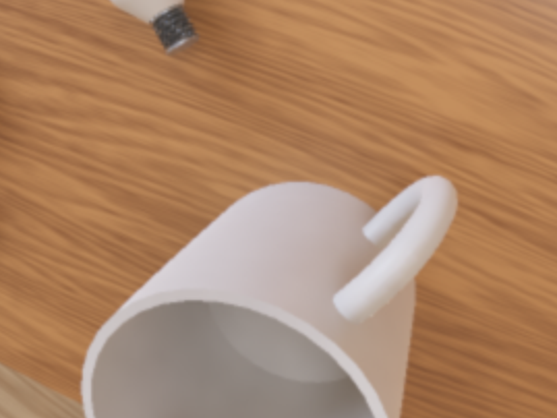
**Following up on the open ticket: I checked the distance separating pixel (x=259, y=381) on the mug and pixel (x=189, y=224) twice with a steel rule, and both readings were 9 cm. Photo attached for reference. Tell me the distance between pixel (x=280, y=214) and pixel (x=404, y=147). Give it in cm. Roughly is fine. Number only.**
7

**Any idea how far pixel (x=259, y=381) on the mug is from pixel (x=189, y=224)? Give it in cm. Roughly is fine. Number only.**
9

